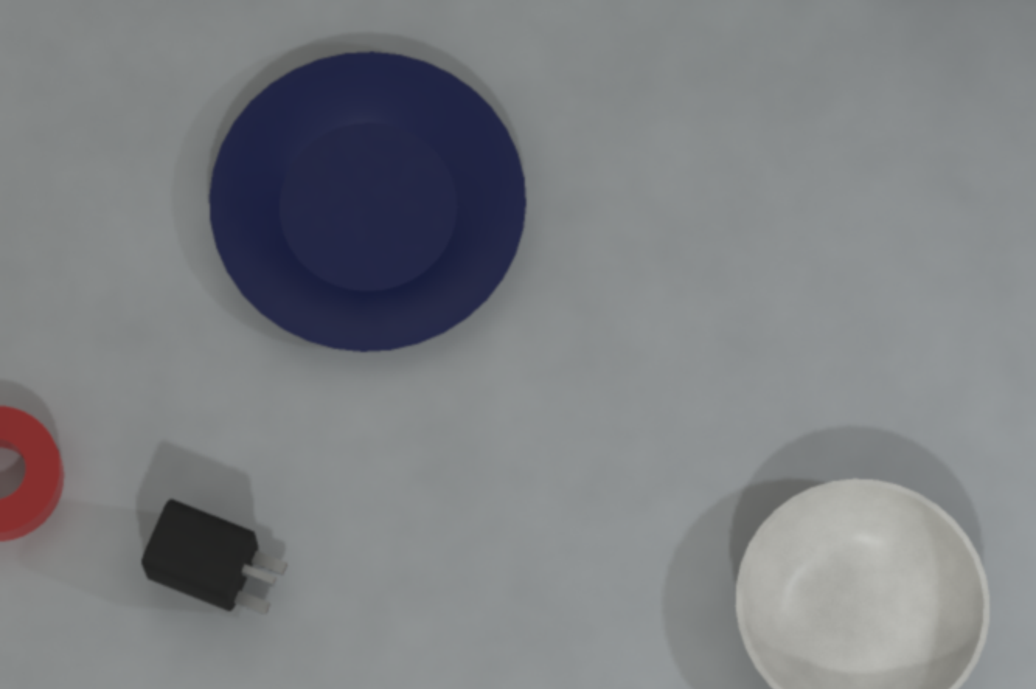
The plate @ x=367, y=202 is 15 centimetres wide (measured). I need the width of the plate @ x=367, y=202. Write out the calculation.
Physical size = 15.0 cm (your figure)
So the width is 15.0 cm.
